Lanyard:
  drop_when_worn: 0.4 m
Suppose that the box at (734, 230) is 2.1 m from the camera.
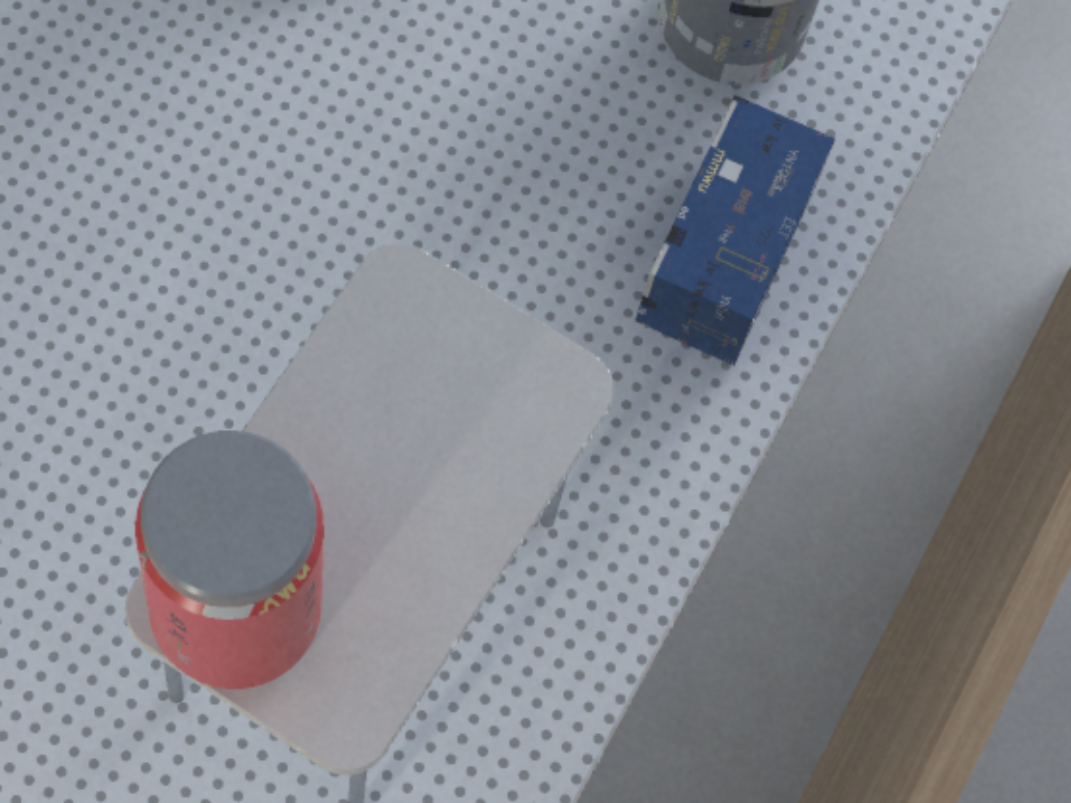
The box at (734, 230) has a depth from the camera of 2.1 m.
